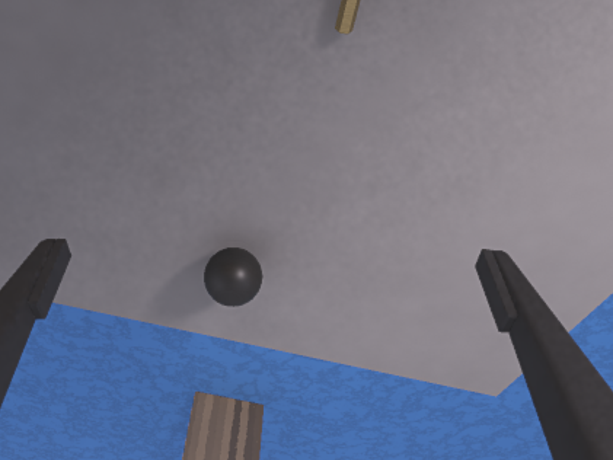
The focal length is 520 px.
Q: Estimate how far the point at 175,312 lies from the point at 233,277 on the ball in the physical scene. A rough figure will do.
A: Approximately 0.12 meters.
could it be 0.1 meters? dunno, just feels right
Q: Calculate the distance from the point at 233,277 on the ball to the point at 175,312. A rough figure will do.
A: Estimated: 0.12 meters.
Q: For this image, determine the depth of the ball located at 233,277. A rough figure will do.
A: About 0.36 meters from the camera.
